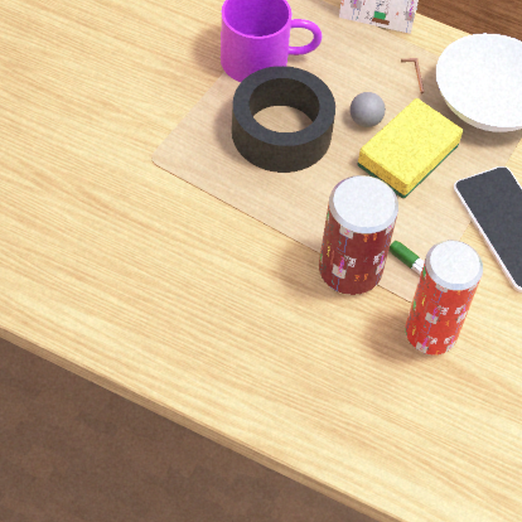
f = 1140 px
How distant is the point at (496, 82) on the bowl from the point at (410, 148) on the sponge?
168 millimeters
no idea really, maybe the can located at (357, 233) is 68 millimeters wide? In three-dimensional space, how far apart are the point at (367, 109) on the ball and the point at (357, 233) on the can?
231 millimeters
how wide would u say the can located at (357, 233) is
63 millimeters
